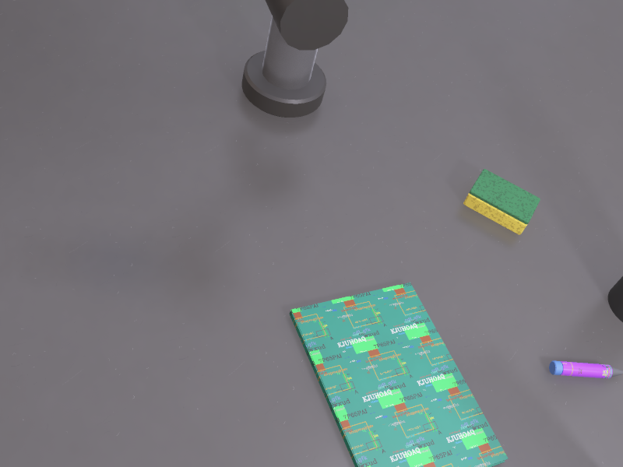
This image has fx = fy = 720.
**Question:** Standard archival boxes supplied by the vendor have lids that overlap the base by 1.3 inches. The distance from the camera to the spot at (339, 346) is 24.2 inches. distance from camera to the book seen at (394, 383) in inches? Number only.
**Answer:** 23.7

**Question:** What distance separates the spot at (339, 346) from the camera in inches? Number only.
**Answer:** 24.2

